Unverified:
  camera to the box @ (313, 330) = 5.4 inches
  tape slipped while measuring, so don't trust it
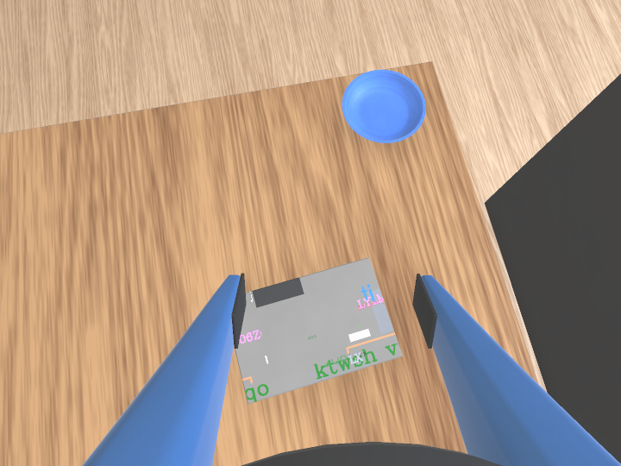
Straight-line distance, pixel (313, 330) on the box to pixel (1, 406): 11.3 inches.
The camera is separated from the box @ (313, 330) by 14.8 inches.
